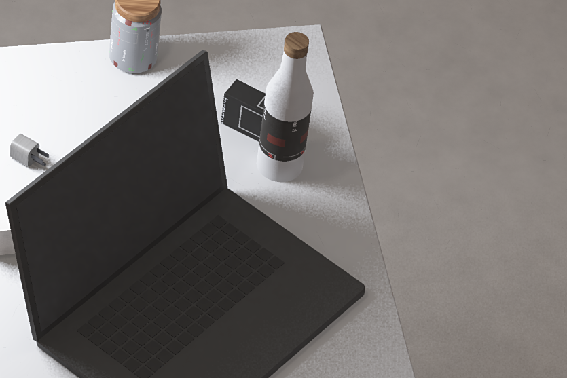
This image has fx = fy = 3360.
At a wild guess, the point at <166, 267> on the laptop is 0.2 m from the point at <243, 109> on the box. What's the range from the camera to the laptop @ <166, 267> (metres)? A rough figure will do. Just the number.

4.2

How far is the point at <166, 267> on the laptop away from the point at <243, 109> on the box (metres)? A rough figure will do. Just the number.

0.3

